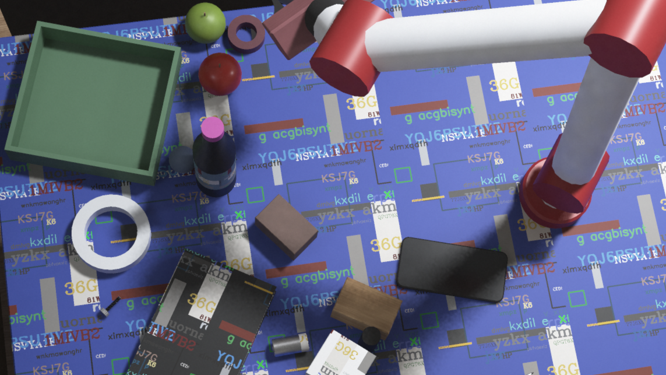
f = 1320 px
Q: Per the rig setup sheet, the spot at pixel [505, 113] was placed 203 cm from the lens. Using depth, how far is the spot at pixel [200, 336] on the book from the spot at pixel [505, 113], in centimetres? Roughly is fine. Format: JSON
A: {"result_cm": 58}
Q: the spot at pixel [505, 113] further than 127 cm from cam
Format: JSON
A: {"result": true}
